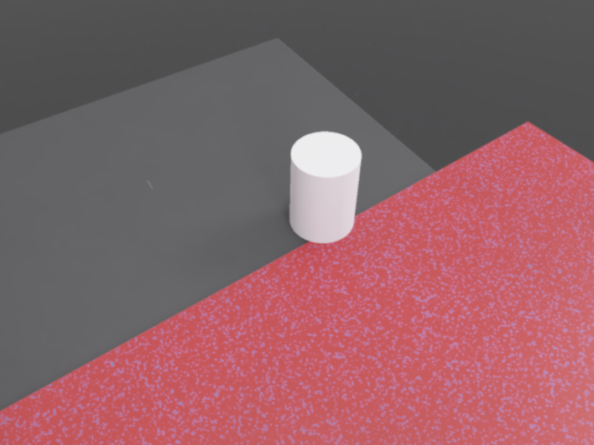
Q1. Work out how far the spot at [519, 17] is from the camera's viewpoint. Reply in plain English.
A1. Close to 95.7 inches.

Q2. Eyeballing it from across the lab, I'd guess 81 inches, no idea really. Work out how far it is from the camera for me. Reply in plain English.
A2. It's about 95.7 inches away.

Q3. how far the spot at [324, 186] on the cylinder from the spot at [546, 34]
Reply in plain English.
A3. It comes to 87.2 inches.

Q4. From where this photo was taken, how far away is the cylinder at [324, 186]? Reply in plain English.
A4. Maybe 14.6 inches.

